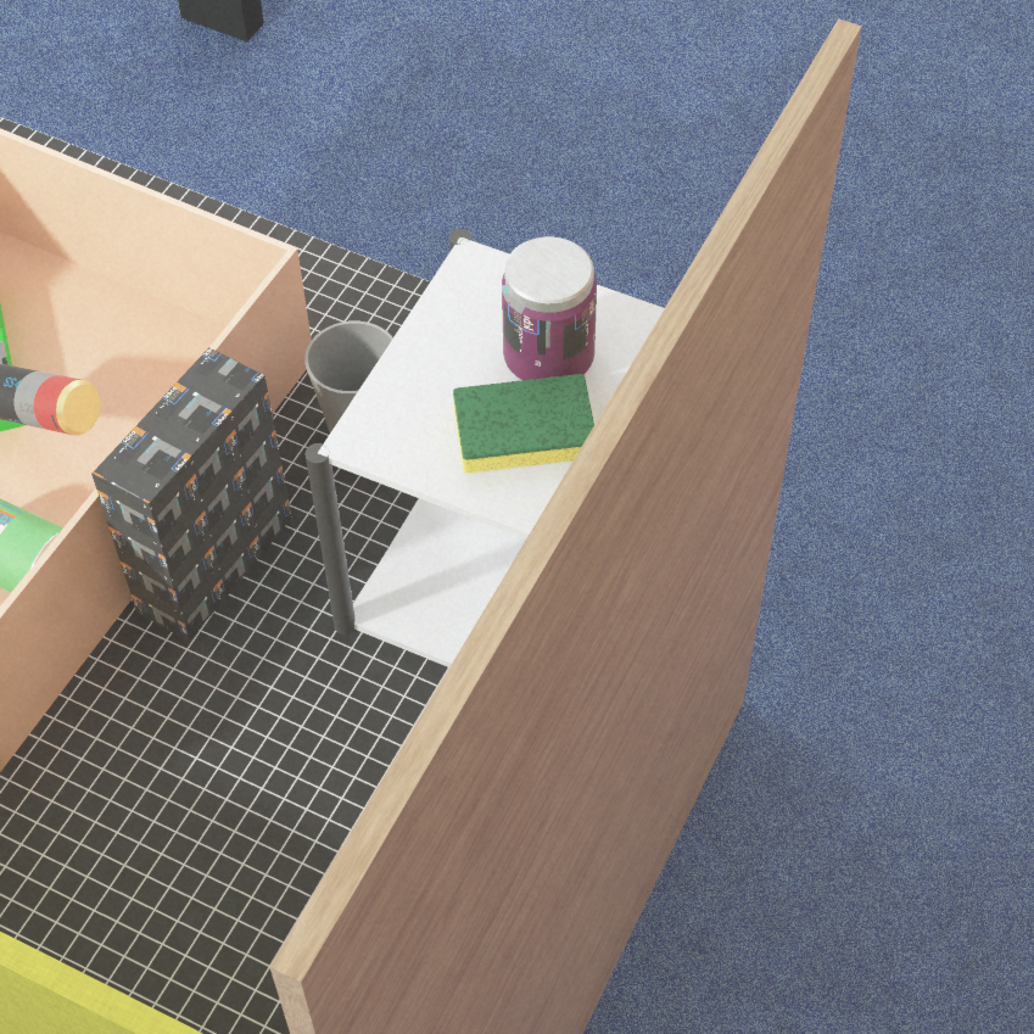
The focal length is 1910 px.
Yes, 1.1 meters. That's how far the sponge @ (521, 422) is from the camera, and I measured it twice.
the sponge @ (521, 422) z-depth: 1.1 meters
